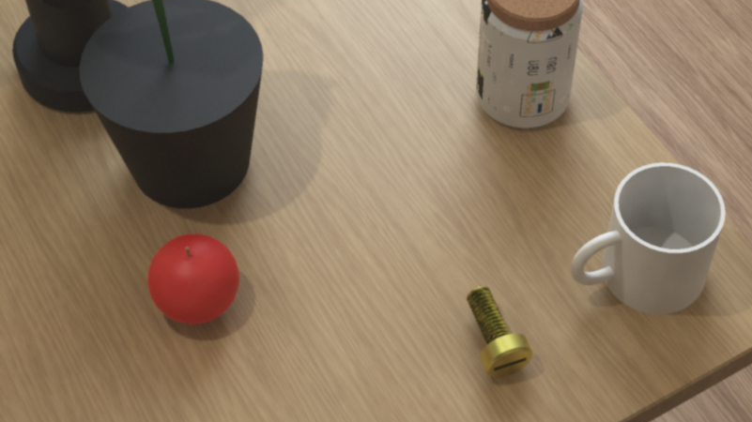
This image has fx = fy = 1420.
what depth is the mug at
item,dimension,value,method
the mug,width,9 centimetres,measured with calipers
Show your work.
Actual size ~ 9.0 cm (as stated)
Edge pixels: (611, 215), (711, 261)
Size in pixels = sqrt((711 - 611)**2 + (261 - 215)**2) = 110 px
Distance from the camera = focal length * actual size / size in pixels = 1420 * 9.0 / 110 = 116.2 cm
